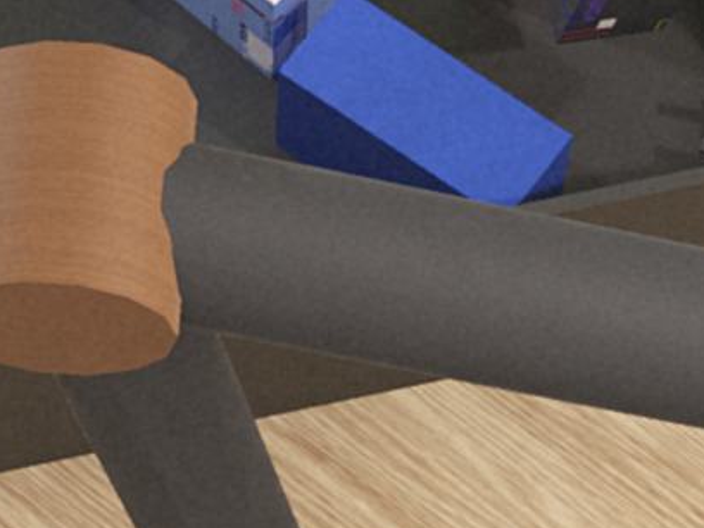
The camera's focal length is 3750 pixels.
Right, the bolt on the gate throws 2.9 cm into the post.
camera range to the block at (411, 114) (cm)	171.3
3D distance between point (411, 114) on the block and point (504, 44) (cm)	12.2
